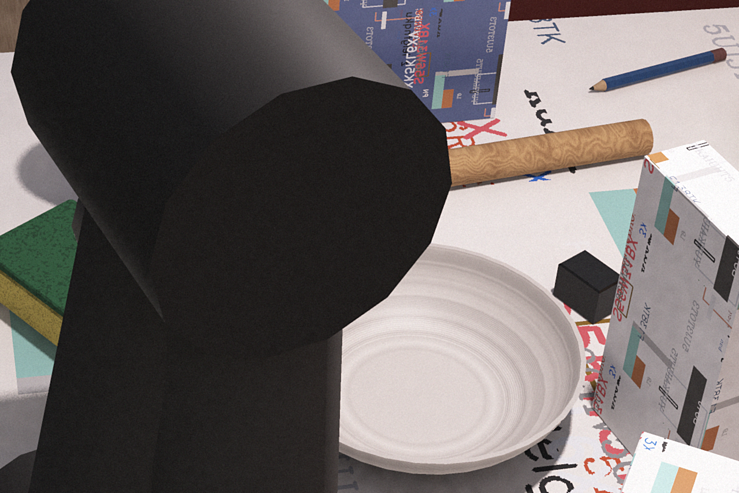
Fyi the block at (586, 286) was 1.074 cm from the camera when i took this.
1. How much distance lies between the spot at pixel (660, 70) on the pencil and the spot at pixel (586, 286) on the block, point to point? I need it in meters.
0.286m.
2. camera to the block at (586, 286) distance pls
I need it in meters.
About 1.074m, going by the photo. Is 1.074 cm a typo?
